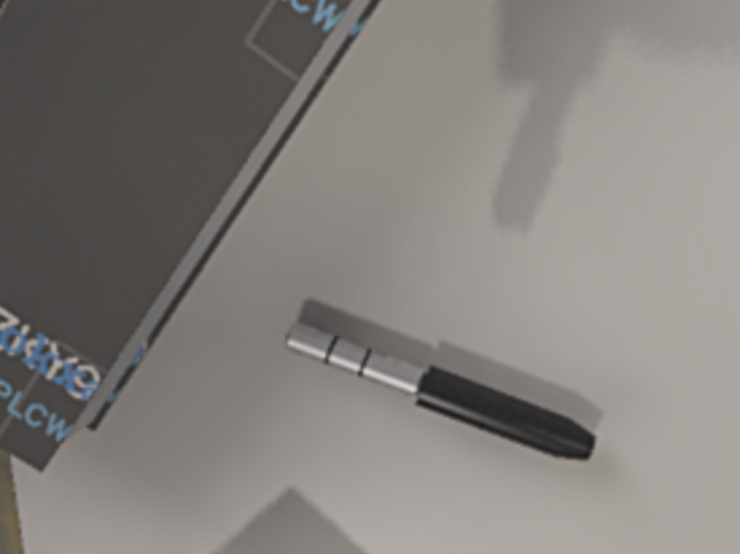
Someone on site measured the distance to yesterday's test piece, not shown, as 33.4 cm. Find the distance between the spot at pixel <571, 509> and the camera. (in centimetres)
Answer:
Approx. 18.8 cm.
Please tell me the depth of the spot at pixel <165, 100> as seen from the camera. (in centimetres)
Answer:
Approx. 16.3 cm.
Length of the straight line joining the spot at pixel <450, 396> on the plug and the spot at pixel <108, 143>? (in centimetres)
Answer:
Approx. 8 cm.
